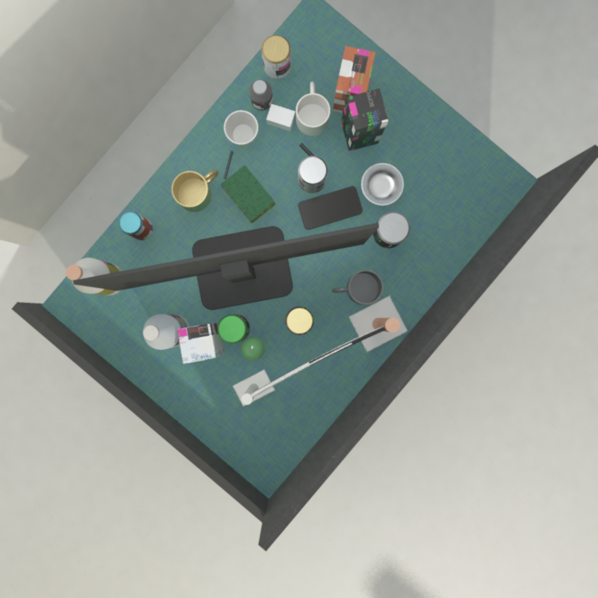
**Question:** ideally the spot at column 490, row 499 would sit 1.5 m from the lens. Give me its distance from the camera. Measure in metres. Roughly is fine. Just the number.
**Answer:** 2.5

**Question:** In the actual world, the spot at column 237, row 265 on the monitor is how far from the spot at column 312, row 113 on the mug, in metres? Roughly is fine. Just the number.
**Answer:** 0.5

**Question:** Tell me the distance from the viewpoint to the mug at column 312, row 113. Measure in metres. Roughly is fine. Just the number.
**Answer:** 1.9

